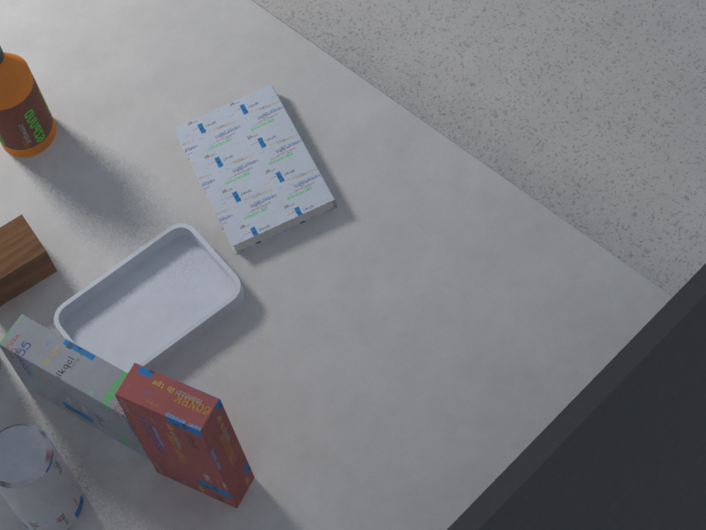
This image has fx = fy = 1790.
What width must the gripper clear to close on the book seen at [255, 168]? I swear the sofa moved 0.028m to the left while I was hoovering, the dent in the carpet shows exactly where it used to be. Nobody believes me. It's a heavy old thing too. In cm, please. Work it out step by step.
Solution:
Distance ≈ 191.3 cm
Endpoints: (205, 192), (304, 143)
Span in pixels = √((304 - 205)² + (192 - 143)²) = 110 px
Real span = distance · span in pixels / focal length = 191.3 · 110 / 1790 = 11.8 cm
